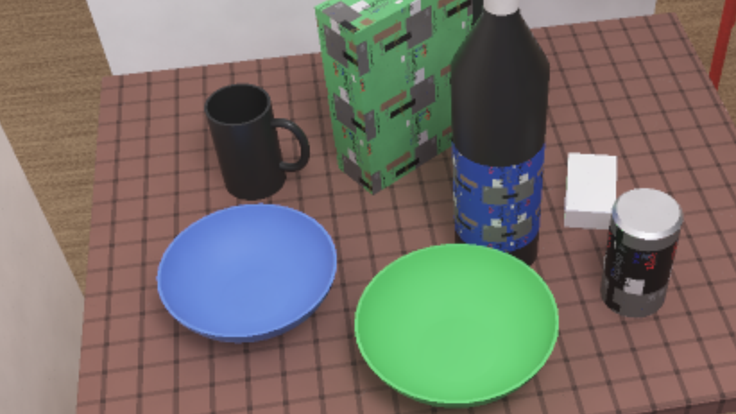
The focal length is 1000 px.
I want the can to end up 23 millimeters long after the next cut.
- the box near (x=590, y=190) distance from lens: 1071 millimeters
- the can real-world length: 131 millimeters
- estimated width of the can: 62 millimeters
